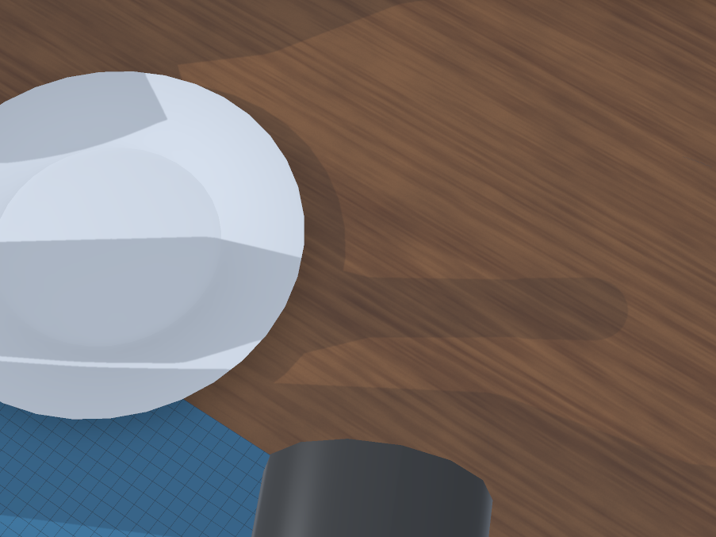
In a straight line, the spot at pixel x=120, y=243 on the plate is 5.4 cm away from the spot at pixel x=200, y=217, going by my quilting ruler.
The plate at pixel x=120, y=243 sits 105.9 cm from the camera.
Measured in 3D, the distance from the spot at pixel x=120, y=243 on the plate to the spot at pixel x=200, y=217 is 5.4 cm.
